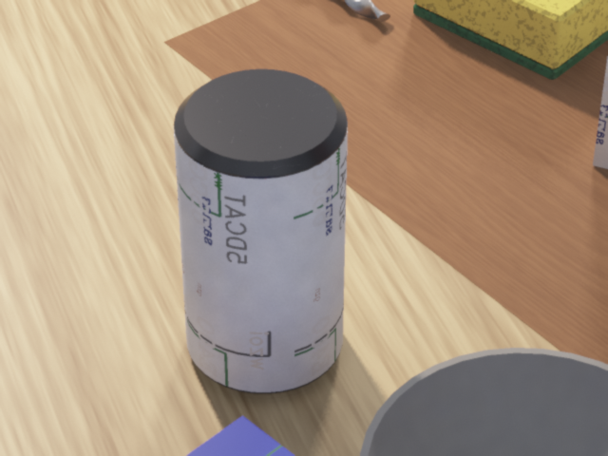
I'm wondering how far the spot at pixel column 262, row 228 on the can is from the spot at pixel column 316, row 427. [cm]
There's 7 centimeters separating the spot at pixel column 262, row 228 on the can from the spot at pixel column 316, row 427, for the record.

It comes to 7 centimetres.

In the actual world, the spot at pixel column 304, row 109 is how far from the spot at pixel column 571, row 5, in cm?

Straight line: 18.3 centimetres.

